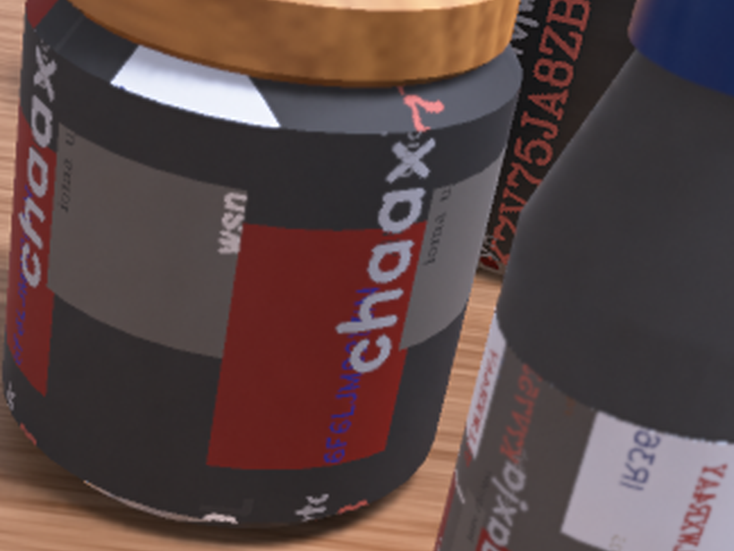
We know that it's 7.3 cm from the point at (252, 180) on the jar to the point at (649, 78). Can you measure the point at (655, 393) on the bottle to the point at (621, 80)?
3.6 cm

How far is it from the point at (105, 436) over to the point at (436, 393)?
6 cm

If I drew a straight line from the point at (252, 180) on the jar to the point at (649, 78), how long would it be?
7.3 cm

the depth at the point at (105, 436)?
25.3 cm

